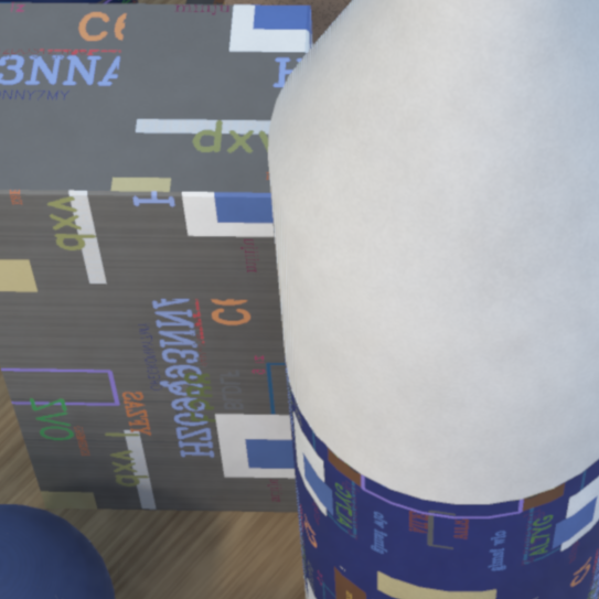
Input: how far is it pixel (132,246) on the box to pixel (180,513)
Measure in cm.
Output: 14.6 cm.
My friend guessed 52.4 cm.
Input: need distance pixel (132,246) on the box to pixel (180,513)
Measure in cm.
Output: 14.6 cm.
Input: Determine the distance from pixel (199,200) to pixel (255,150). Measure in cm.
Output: 2 cm.
